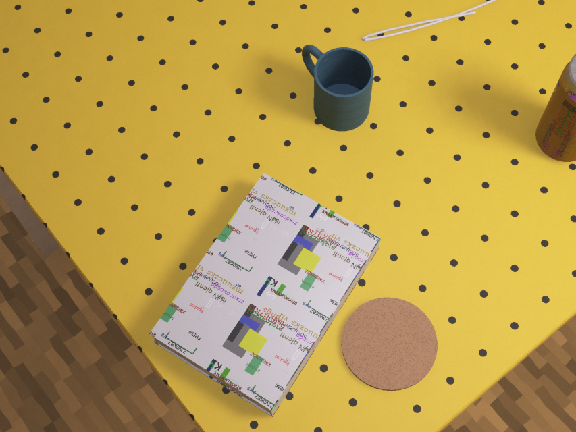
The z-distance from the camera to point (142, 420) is 174.1 cm.
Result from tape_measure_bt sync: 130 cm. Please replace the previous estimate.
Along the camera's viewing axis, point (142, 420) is 130 cm out.
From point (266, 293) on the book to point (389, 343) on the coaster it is 10.6 cm.
